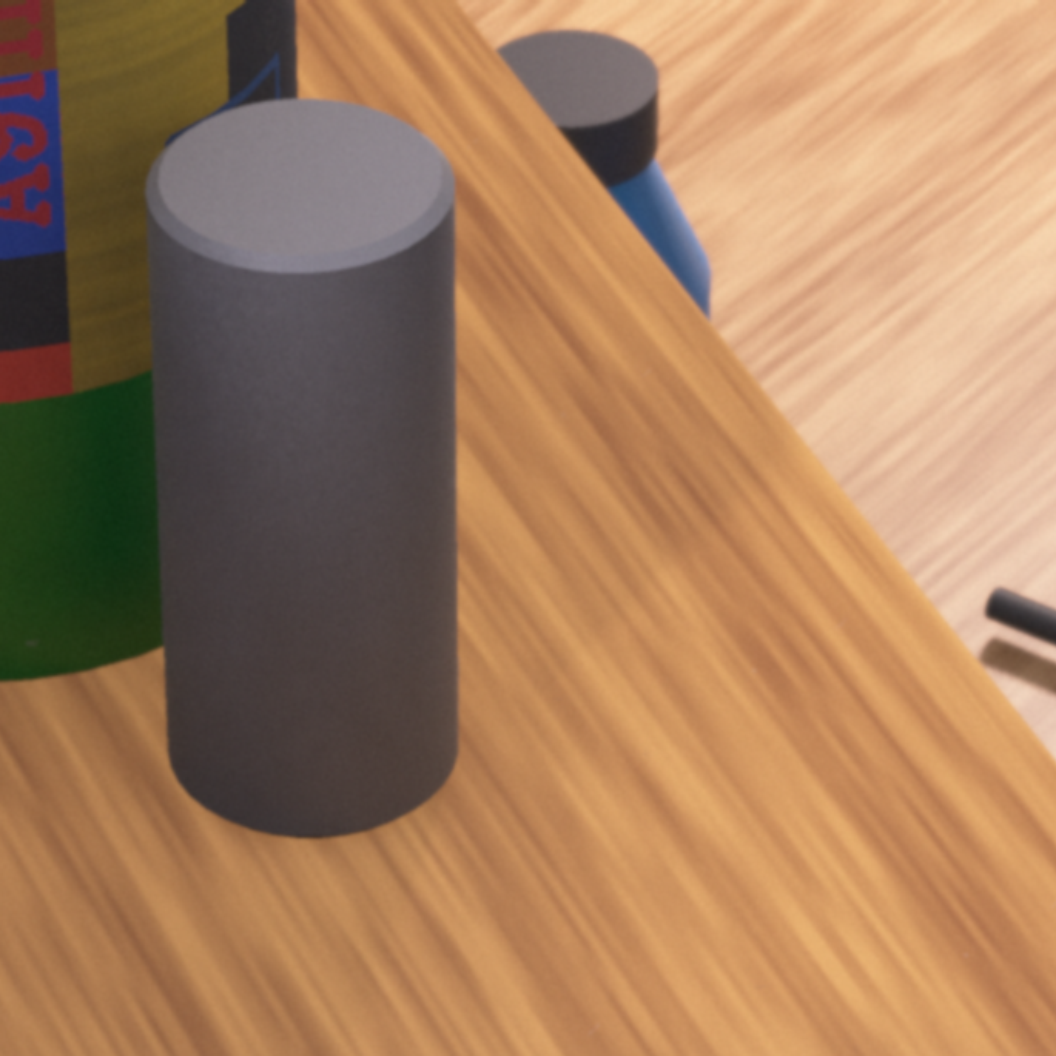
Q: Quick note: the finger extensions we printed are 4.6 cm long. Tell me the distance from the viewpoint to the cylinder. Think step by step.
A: Actual size ~ 3.3 cm
Opposite edges: (157, 471), (454, 465)
Size in the image = sqrt((454 - 157)**2 + (471 - 465)**2) = 297 px
Focal length ~ 6870 px
Distance = focal length * actual size / size in the image = 6870 * 3.3 / 297 = 76.3 cm
